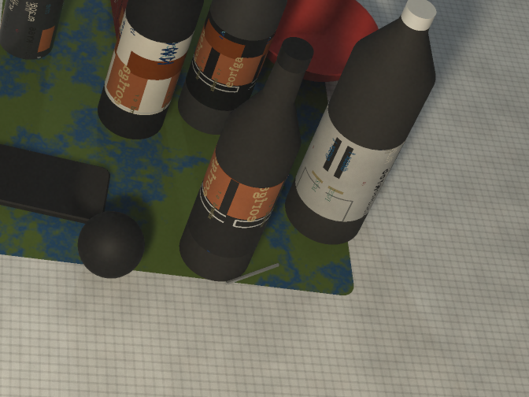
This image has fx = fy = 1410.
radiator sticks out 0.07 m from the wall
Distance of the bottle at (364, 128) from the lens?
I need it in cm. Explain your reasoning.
Actual span ≈ 8.6 cm
Edge pixels: (330, 100), (406, 138)
Span in the image = √((406 - 330)² + (138 - 100)²) = 85 px
Distance = focal length · actual span / span in the image = 1410 · 8.6 / 85 = 142.7 cm
